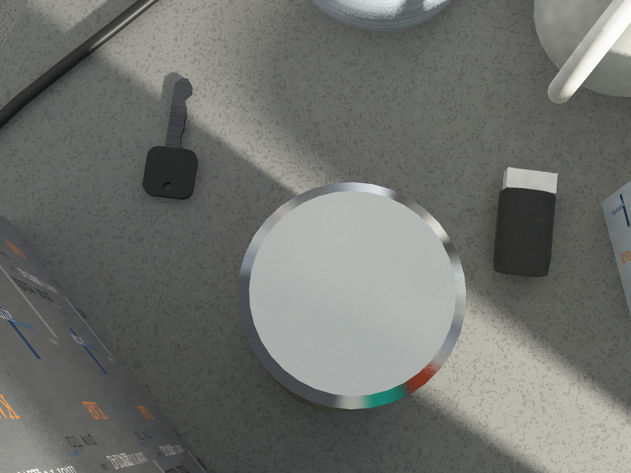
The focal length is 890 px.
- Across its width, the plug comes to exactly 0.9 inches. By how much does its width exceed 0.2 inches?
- 0.7 inches
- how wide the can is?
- 2.7 inches
